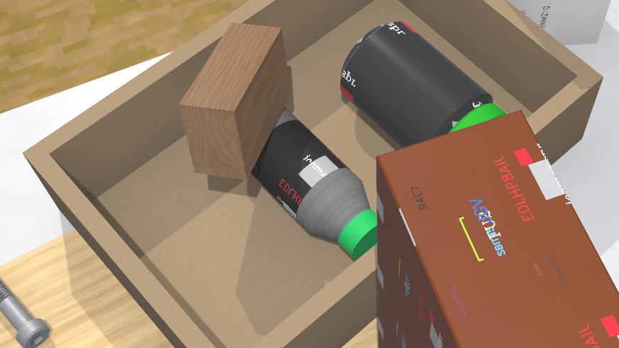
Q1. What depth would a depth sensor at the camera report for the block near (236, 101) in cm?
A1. 54.1 cm

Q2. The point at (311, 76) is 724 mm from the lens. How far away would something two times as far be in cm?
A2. 144.8 cm

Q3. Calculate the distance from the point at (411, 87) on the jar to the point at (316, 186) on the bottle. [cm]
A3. 9.3 cm

